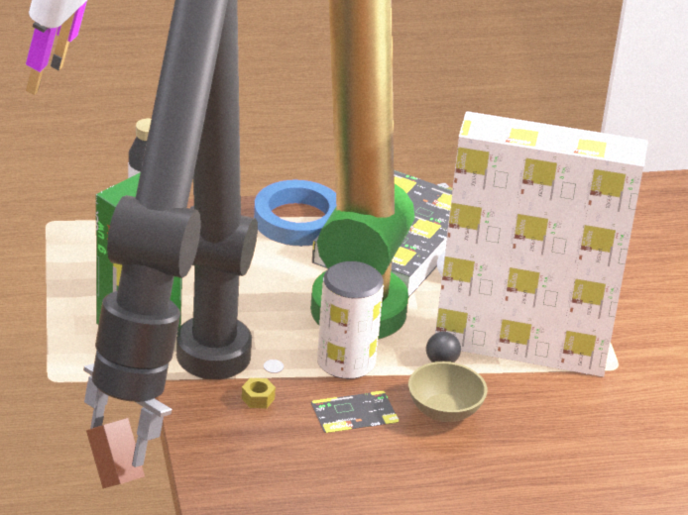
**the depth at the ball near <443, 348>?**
2.3 metres.

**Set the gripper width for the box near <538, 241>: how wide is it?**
0.19 metres.

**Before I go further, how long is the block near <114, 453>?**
0.06 metres.

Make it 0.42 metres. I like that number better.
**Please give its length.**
0.06 metres.

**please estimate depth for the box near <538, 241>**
2.23 metres.

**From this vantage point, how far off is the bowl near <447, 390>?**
2.28 metres.

